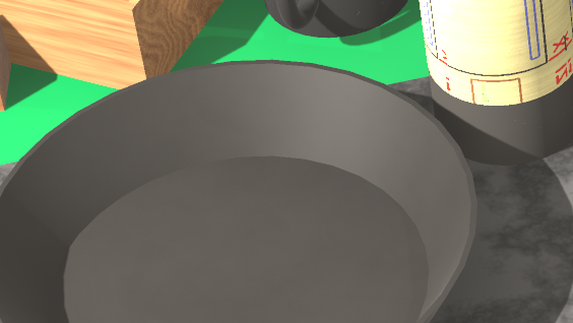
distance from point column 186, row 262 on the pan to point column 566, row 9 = 0.22 metres
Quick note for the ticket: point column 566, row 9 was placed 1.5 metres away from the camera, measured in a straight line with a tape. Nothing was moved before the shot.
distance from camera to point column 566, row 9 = 1.5 metres
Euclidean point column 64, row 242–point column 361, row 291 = 0.15 metres
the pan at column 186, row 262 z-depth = 1.52 metres
